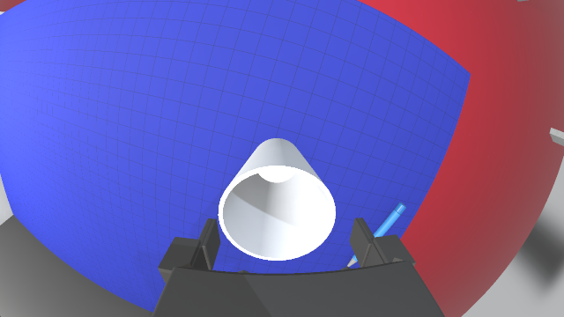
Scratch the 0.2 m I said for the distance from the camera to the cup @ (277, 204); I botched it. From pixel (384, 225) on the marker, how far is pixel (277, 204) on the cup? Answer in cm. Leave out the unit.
17
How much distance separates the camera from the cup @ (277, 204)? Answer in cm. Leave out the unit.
20.6
